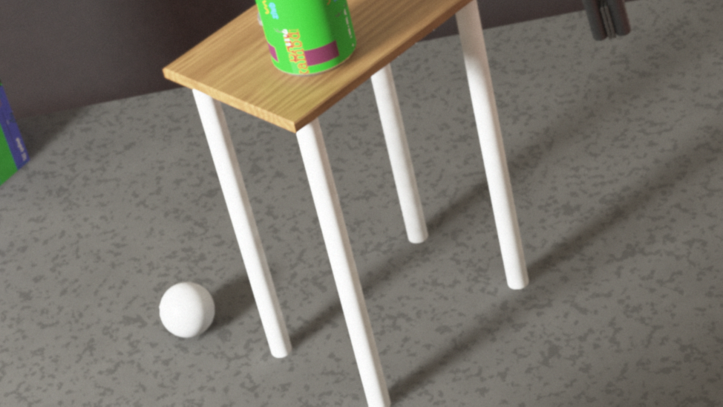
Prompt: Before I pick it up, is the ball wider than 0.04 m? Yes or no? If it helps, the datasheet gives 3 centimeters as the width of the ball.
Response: no

